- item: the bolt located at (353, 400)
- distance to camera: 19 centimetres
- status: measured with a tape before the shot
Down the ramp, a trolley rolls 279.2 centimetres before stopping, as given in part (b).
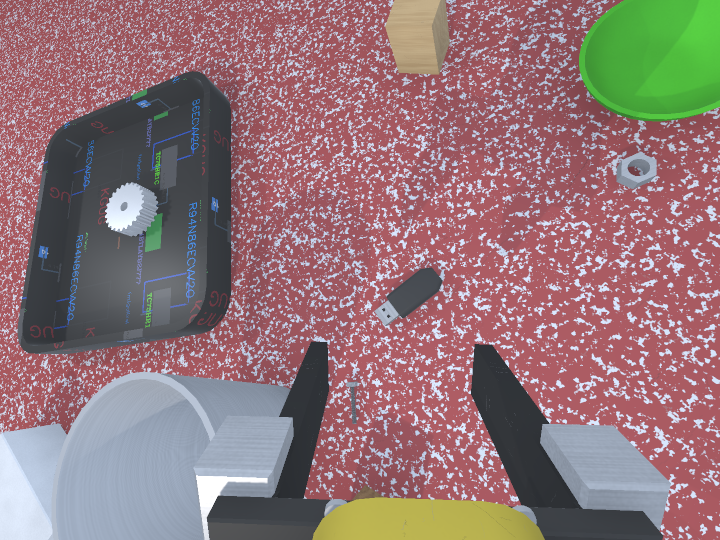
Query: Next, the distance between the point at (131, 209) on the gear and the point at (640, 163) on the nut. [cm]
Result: approx. 32.2 centimetres
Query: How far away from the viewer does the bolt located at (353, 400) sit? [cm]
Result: 19 centimetres
